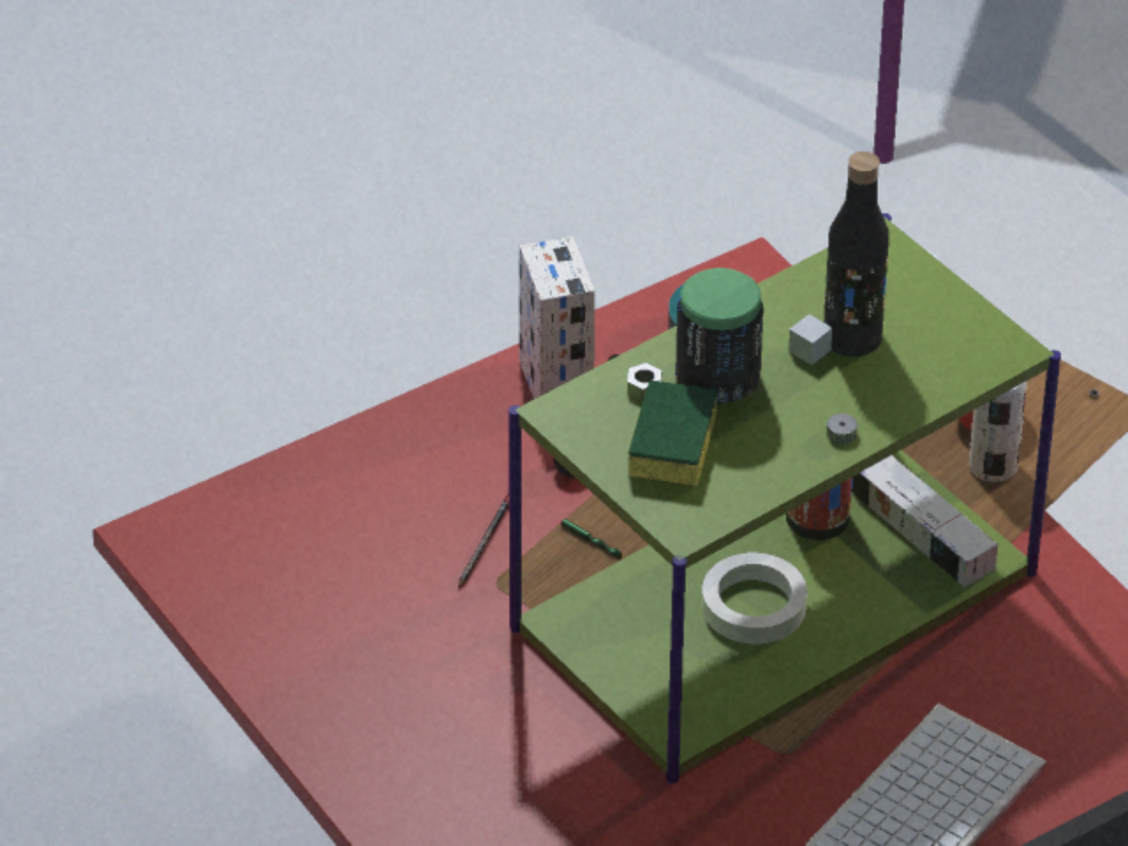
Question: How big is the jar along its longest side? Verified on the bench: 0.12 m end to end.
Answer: 0.12 m

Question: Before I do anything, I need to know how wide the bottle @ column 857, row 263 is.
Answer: 0.06 m

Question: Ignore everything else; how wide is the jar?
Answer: 0.08 m

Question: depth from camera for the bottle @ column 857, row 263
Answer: 4.49 m

